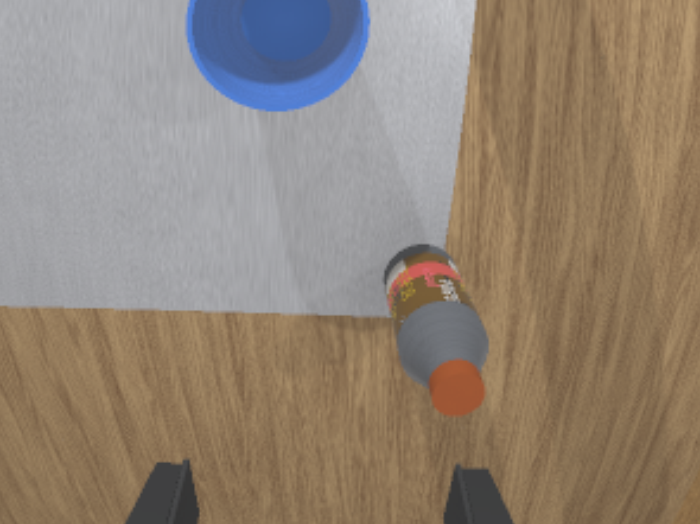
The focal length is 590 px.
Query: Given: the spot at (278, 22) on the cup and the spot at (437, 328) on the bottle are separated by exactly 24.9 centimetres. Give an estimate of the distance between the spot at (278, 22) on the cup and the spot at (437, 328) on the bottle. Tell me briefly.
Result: It comes to 24.9 centimetres.
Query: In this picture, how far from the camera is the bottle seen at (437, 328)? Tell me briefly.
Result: The camera is 39.3 centimetres from the bottle seen at (437, 328).
